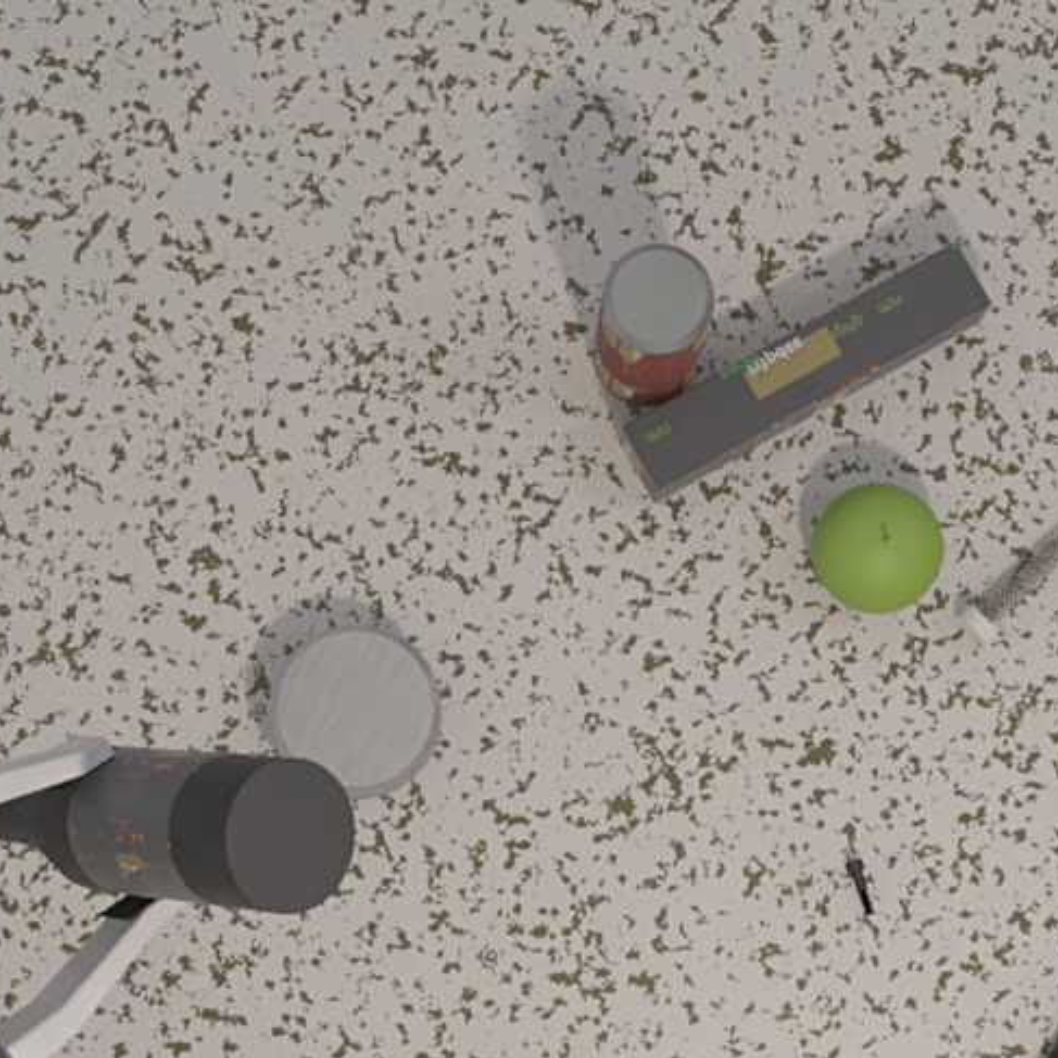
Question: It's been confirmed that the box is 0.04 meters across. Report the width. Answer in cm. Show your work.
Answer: Real size ≈ 4.0 cm, as given
There's nothing to calculate: the width is 4.0 cm.
